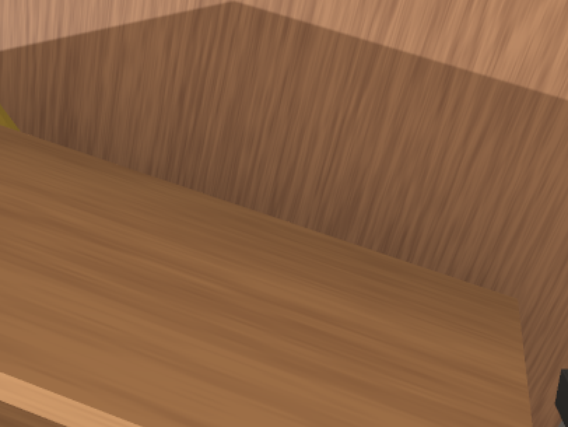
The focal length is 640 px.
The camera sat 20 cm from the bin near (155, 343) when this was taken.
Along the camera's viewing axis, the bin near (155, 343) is 20 cm out.
